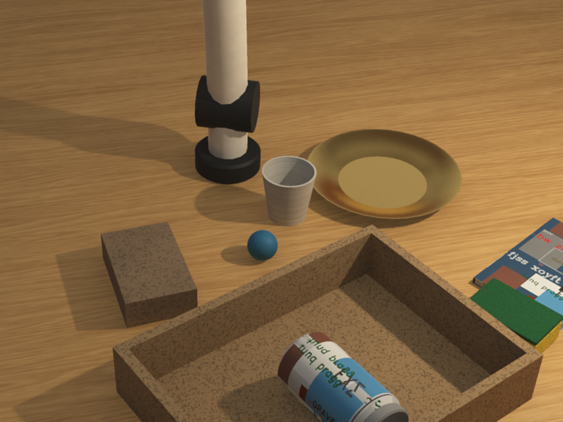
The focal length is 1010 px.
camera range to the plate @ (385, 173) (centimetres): 158.2
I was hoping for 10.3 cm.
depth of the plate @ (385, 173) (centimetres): 158.2
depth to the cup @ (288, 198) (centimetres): 143.2
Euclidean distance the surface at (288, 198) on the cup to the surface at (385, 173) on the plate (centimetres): 21.8
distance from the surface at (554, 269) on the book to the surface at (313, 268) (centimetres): 35
